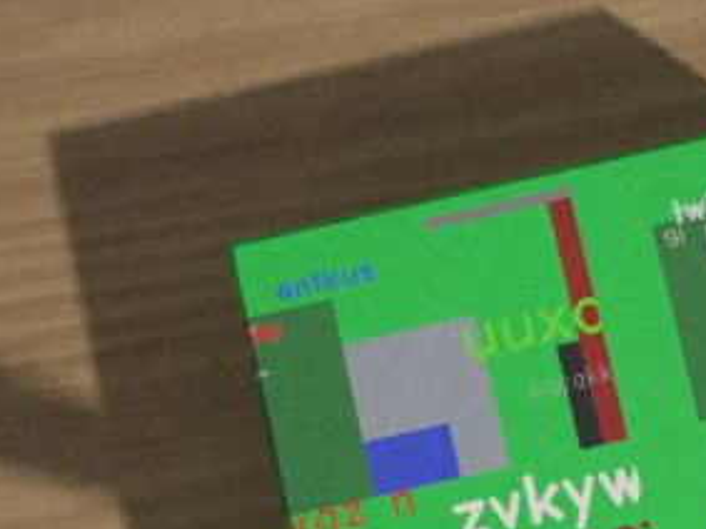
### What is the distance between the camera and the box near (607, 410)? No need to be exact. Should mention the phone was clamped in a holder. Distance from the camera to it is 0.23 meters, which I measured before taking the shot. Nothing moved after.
0.23 meters

